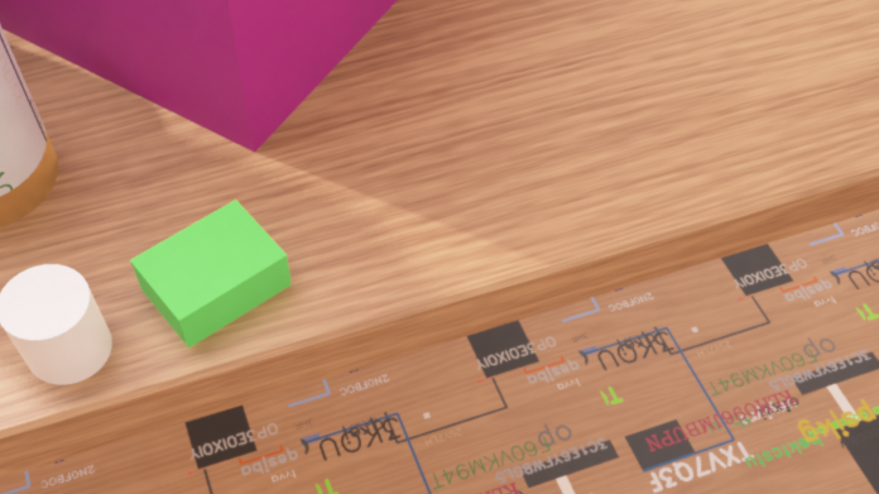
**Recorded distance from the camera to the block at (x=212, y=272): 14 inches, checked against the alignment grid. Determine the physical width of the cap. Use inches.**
1.2 inches wide.

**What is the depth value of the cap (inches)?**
13 inches from the camera.

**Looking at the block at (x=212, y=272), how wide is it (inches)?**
2 inches wide.

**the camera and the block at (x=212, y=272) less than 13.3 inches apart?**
No

